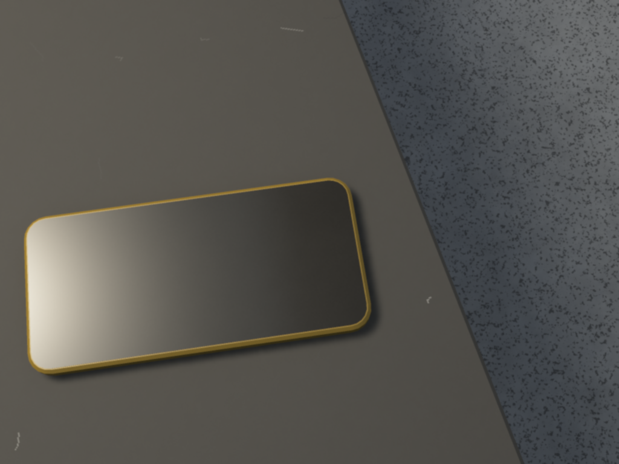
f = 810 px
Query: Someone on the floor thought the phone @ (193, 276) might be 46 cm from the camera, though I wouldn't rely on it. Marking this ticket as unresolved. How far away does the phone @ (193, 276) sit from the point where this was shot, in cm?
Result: 36.4
